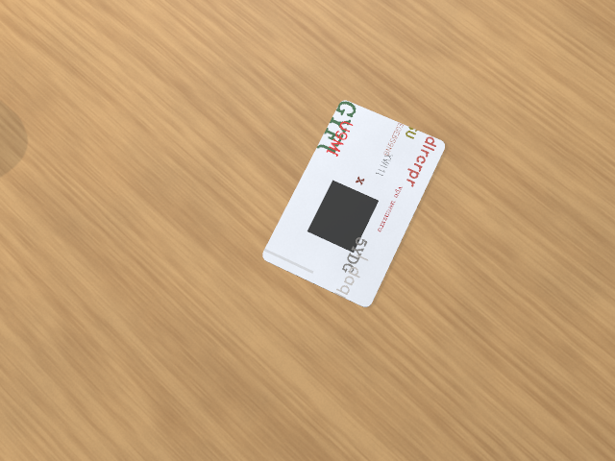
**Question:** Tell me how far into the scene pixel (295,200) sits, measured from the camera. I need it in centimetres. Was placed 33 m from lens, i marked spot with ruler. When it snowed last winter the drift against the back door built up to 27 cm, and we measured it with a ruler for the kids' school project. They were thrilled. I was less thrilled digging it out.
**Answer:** 33 m can't be right. It looks like about 33 cm.

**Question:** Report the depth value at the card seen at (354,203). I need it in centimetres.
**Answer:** roughly 33 cm

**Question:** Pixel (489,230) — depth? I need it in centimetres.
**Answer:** roughly 32 cm

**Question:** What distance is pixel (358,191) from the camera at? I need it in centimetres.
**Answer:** roughly 33 cm

